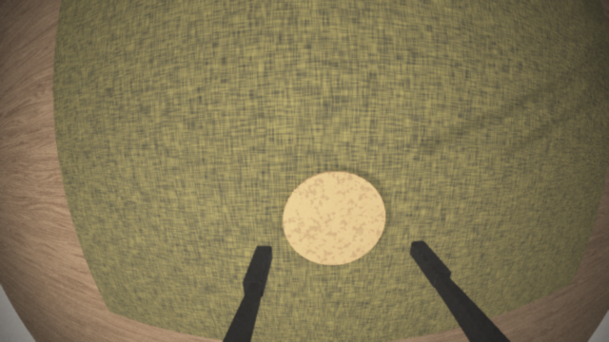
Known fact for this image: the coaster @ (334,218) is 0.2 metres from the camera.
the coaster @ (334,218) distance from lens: 0.2 metres
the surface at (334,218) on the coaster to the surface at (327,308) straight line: 0.105 metres
